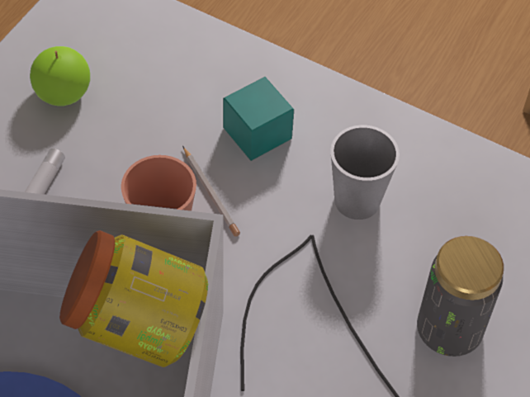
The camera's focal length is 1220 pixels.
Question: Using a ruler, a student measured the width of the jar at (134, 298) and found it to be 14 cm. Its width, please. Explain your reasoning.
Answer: Real size ≈ 14.0 cm (from the question)
There's nothing to calculate: the width is 14.0 cm.
